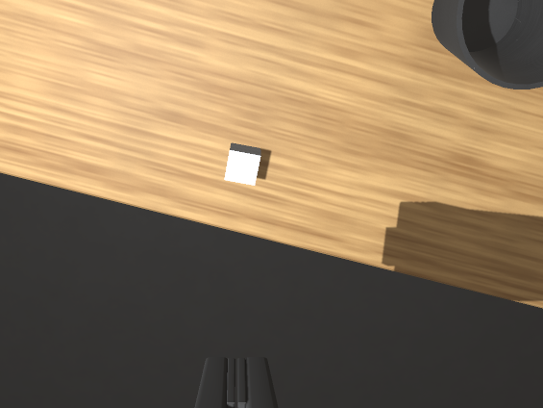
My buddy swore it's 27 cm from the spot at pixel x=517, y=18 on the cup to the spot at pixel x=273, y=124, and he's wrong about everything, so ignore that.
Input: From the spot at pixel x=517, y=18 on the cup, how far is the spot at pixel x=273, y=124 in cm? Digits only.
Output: 17.9
